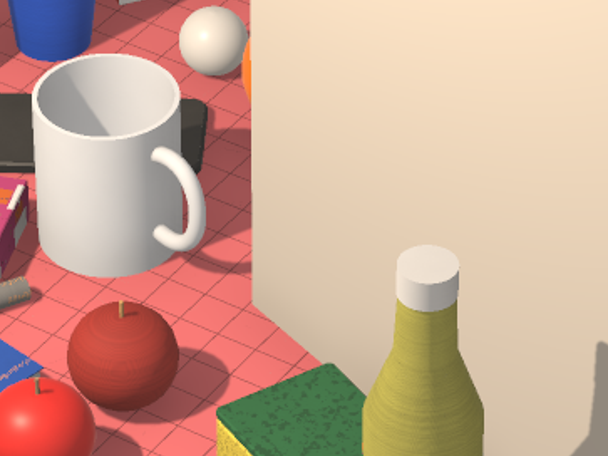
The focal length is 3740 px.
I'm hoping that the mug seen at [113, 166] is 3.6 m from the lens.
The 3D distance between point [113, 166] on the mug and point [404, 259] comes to 0.3 m.
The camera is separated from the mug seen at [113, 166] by 2.1 m.
